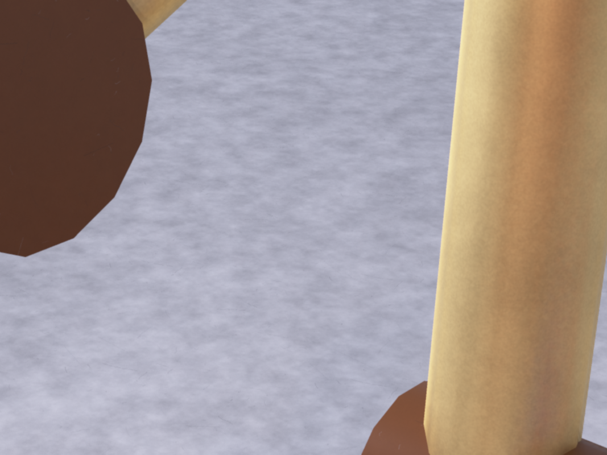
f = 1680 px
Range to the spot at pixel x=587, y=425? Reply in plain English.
Along the camera's viewing axis, the spot at pixel x=587, y=425 is 101.4in out.
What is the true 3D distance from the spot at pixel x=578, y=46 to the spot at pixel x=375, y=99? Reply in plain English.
The segment joining the spot at pixel x=578, y=46 and the spot at pixel x=375, y=99 has a length of 139.3in.
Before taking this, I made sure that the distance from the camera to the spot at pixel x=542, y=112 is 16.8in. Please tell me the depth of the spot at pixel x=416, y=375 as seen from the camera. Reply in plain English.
The depth of the spot at pixel x=416, y=375 is 106.9in.
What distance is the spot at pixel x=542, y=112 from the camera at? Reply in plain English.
Measured from the camera, the spot at pixel x=542, y=112 is 16.8in away.
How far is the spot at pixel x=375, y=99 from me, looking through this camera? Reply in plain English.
Relative to the camera, the spot at pixel x=375, y=99 sits at a depth of 156in.
